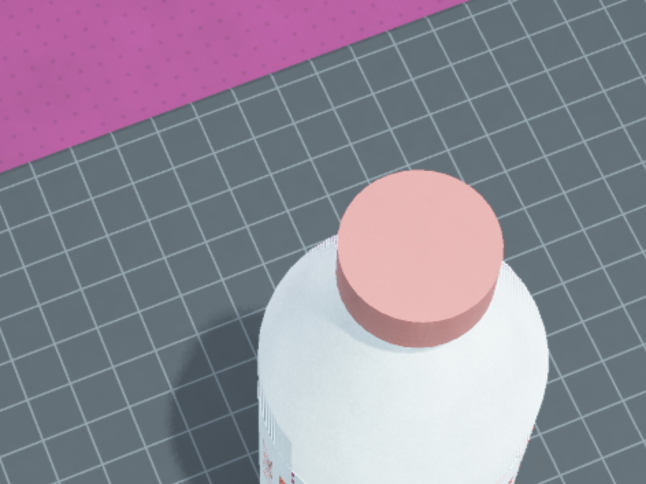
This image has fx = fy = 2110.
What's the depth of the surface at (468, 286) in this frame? 379 mm
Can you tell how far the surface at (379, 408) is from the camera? 406 mm
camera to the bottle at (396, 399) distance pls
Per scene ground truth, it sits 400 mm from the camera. 400 mm
